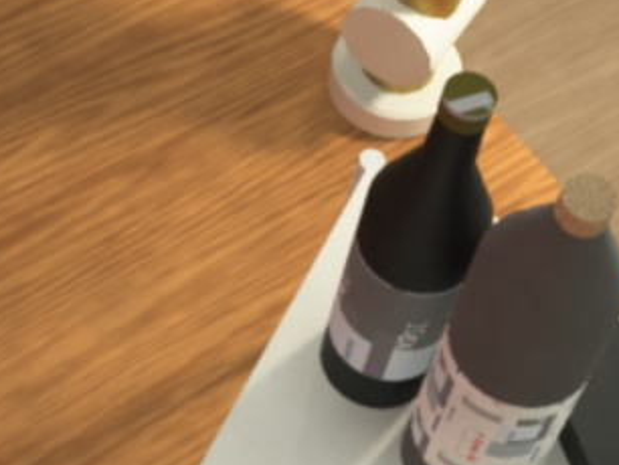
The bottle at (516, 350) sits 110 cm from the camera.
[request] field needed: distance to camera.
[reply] 110 cm
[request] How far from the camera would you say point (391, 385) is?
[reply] ~127.1 cm
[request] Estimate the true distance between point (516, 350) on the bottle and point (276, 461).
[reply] ~22.4 cm
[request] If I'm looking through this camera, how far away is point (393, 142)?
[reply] ~167.8 cm
